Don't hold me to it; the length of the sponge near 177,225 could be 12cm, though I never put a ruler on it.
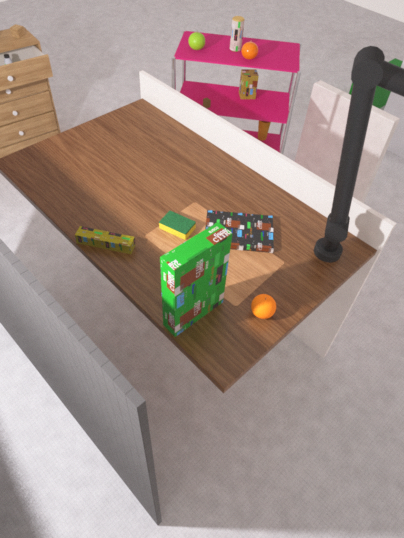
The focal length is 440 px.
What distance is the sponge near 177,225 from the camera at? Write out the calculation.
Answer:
Physical span ≈ 11.7 cm
Endpoints: (162, 218), (192, 231)
Span in pixels = √((192 - 162)² + (231 - 218)²) = 33 px
Distance = focal length × physical span / span in pixels = 440 × 11.7 / 33 = 156.0 cm
